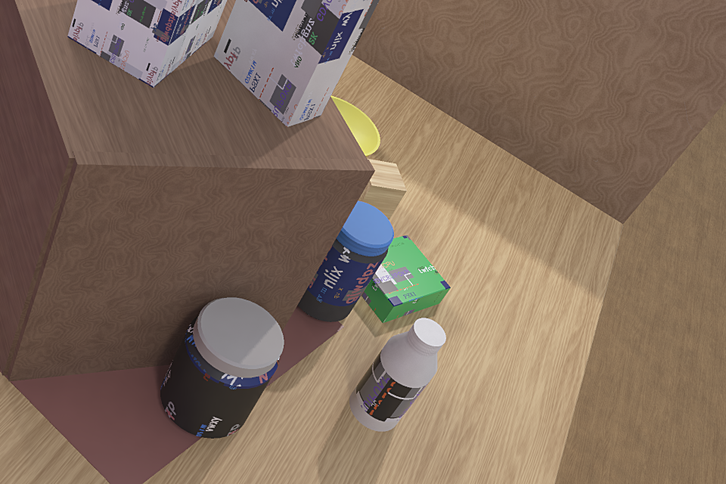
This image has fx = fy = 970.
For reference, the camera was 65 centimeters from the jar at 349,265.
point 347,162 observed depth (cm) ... 53.9
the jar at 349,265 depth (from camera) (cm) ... 65
